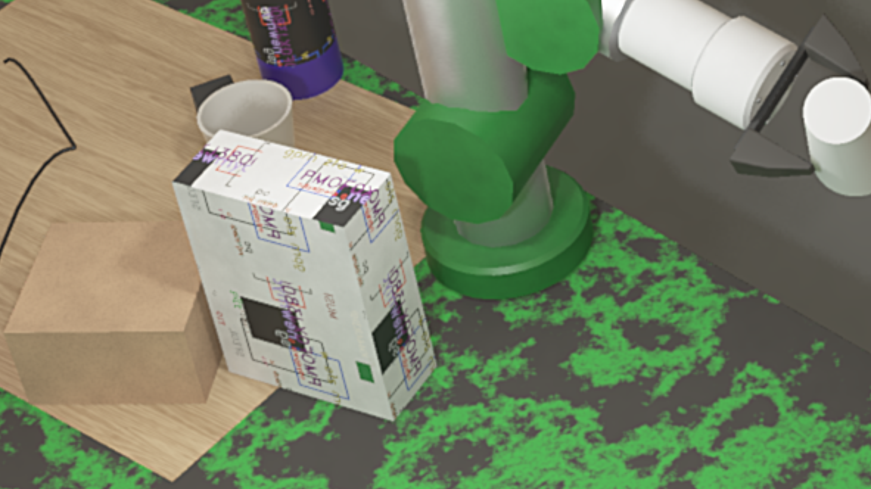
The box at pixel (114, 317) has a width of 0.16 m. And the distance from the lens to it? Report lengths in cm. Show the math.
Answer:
Real size = 16.0 cm (as stated)
Edges: (12, 313), (209, 311)
Apparent size = √((209 − 12)² + (313 − 311)²) = 197 px
Focal length ≈ 2800 px
Depth = focal length × real size ÷ apparent size = 2800 × 16.0 ÷ 197 = 227.4 cm
